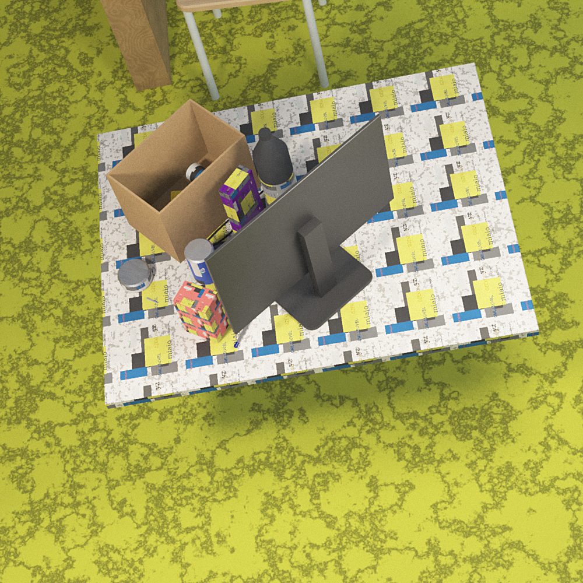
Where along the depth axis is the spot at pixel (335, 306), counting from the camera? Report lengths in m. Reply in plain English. Along the camera's viewing axis, the spot at pixel (335, 306) is 3.15 m out.
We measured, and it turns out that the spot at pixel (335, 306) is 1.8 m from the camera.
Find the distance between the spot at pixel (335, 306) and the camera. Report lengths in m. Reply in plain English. Seen from the camera, the spot at pixel (335, 306) lies at a depth of 1.8 m.
